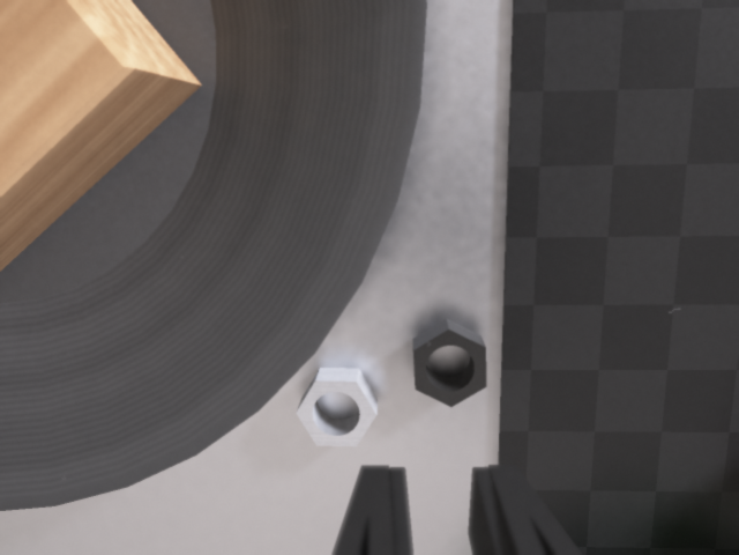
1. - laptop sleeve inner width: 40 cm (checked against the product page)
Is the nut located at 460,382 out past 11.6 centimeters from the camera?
yes
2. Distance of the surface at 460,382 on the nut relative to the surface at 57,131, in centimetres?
9.6 centimeters
